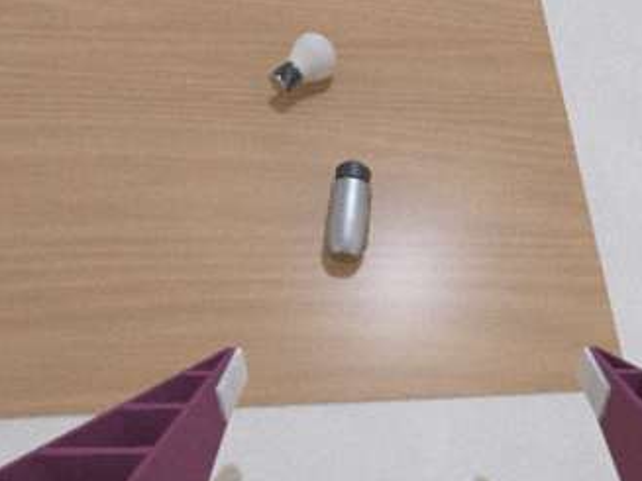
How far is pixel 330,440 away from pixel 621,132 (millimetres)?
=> 263 mm.
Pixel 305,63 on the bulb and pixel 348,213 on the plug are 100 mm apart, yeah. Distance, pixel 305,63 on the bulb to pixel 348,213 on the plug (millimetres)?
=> 100 mm.
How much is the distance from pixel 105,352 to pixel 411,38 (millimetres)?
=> 259 mm.
